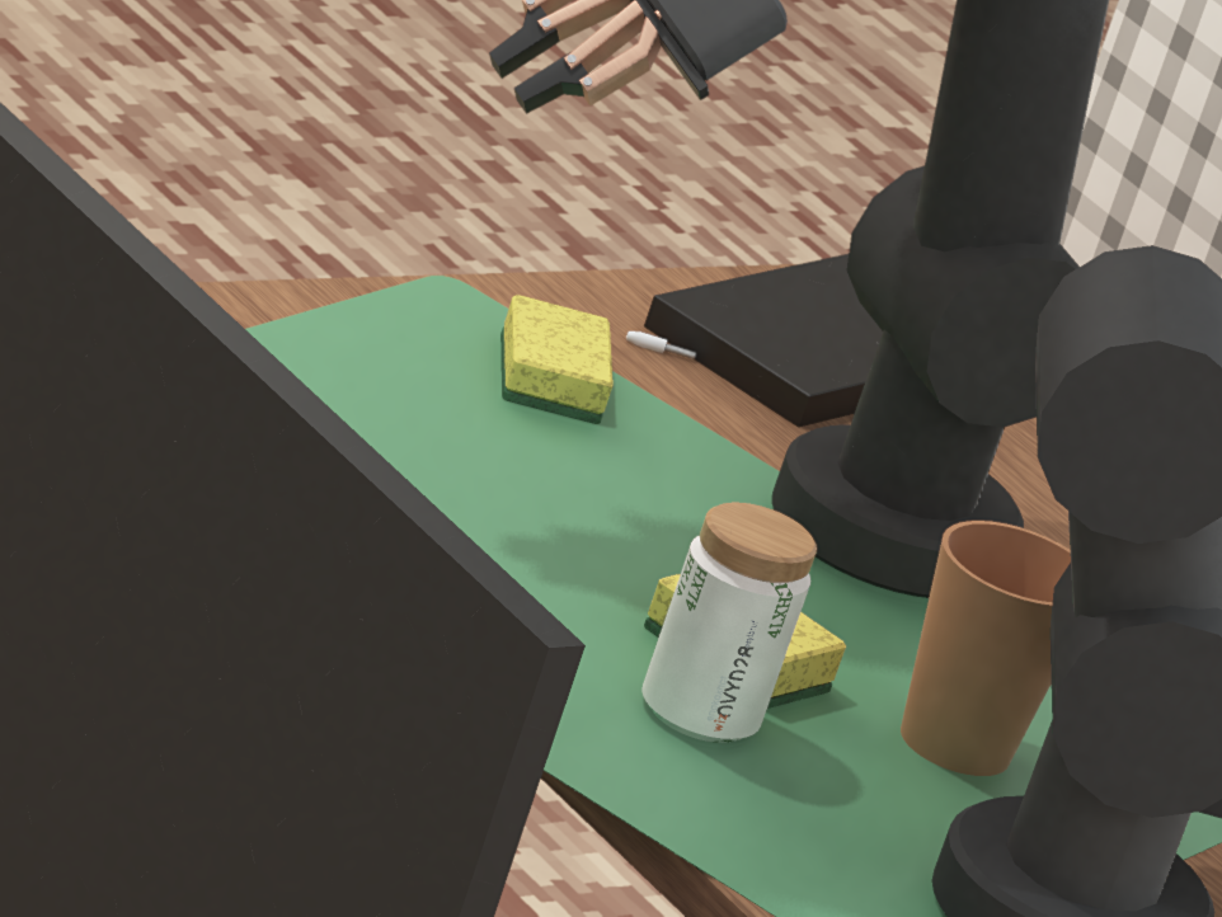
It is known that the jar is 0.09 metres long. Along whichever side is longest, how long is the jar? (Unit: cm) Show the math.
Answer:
Actual span ≈ 9.0 cm (as stated)
There's nothing to calculate: the length is 9.0 cm.
